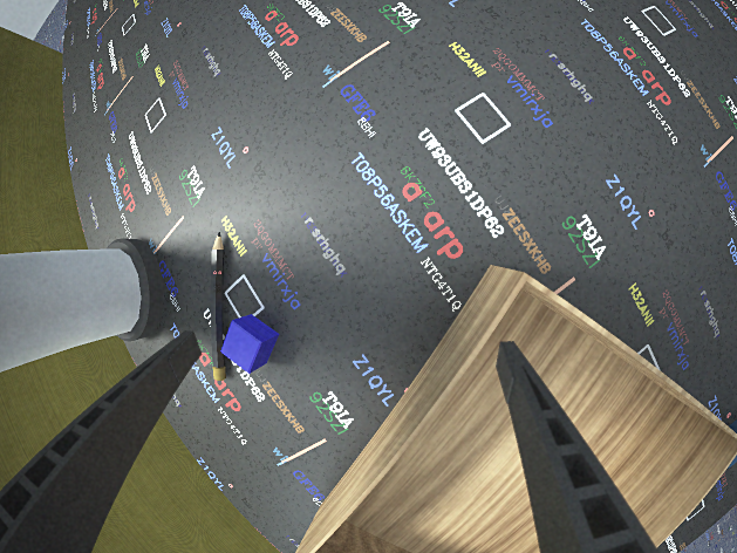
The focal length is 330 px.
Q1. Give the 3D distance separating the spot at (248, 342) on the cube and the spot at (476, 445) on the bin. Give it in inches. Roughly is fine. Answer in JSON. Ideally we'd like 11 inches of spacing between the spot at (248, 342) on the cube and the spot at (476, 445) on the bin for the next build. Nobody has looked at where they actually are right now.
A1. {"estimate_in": 6}

